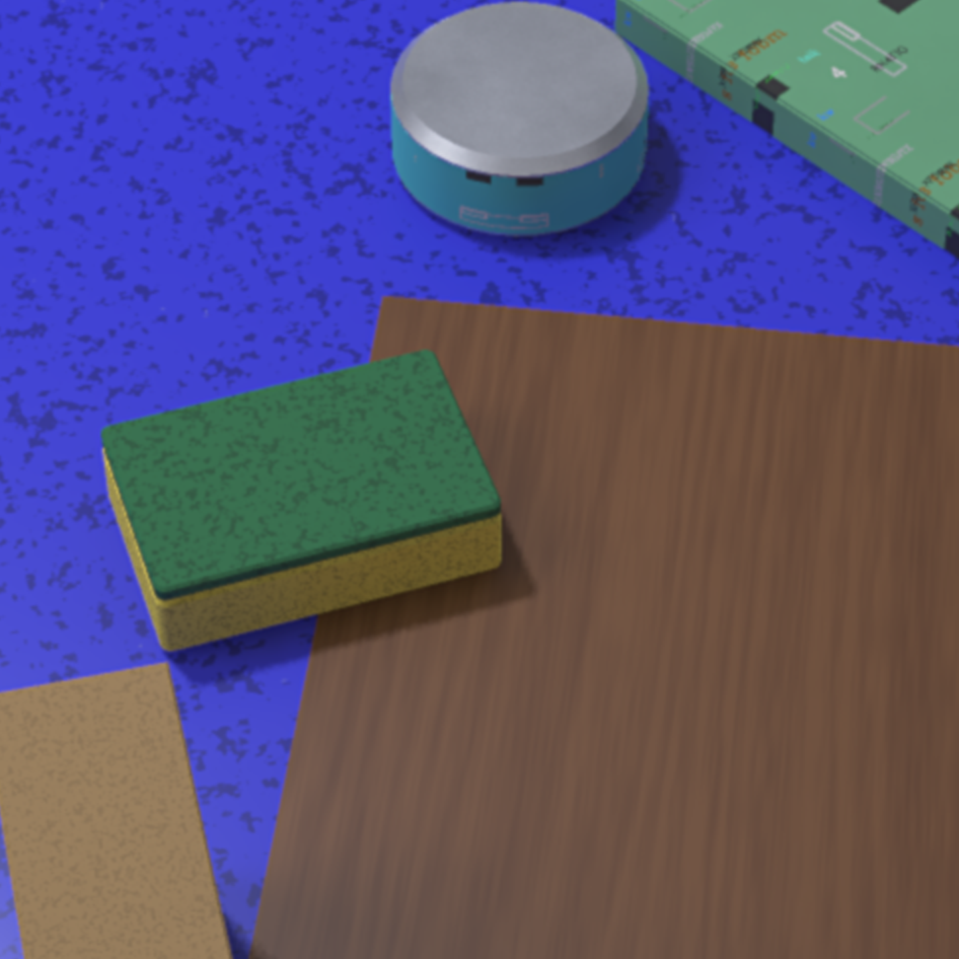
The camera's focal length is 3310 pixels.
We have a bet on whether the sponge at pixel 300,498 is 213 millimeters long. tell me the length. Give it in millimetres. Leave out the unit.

108

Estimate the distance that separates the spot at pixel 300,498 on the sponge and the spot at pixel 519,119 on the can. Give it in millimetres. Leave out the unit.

173

